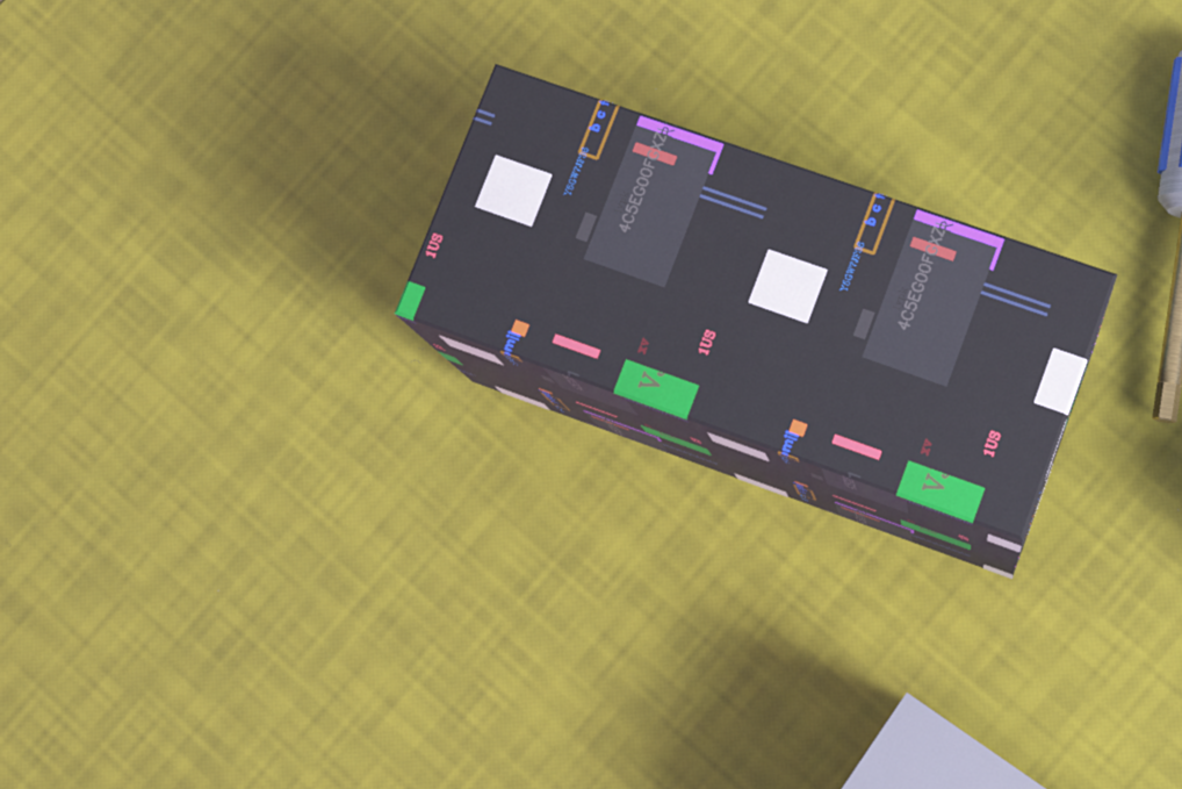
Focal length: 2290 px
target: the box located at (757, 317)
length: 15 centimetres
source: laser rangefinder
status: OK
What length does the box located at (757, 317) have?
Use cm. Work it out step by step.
True size: about 15.0 cm (from the question)
So the length is 15.0 cm.
